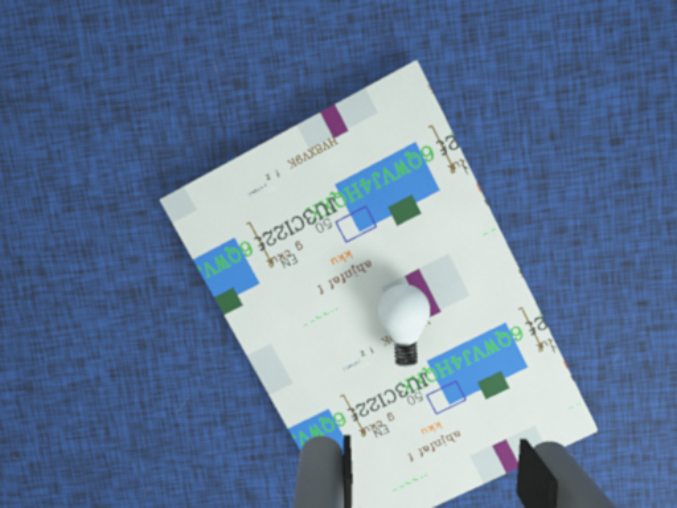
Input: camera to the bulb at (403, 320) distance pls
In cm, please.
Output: Depth: 26.4cm.
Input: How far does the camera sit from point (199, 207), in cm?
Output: Depth: 28.4cm.
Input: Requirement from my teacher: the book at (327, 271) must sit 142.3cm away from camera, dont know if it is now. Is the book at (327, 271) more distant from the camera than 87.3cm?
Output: no
